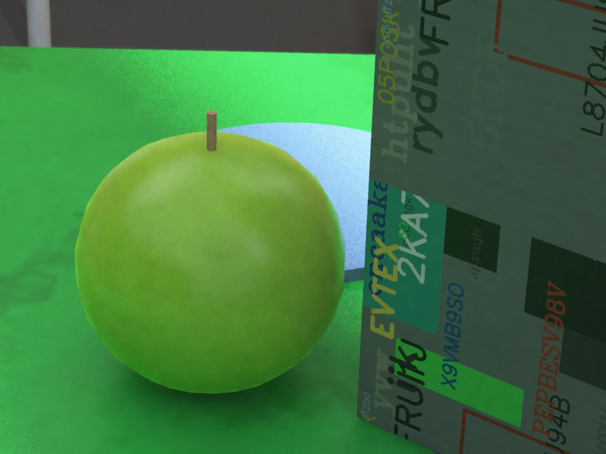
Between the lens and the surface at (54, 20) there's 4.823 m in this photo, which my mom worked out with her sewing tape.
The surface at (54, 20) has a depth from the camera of 4.823 m.
